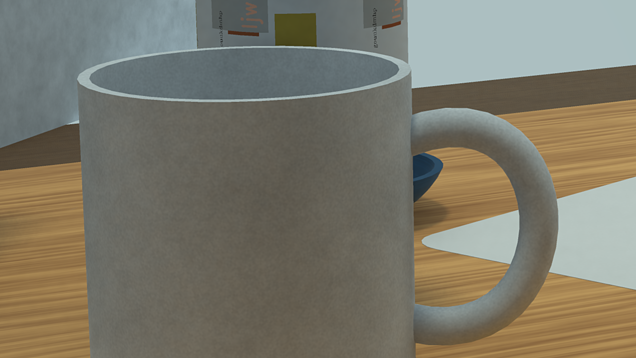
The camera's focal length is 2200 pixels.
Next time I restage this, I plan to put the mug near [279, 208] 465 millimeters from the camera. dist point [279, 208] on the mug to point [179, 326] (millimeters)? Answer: ~38 millimeters
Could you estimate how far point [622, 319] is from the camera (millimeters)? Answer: ~642 millimeters
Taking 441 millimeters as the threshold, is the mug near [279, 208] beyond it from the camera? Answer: Yes
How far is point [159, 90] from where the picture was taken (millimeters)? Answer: ~586 millimeters
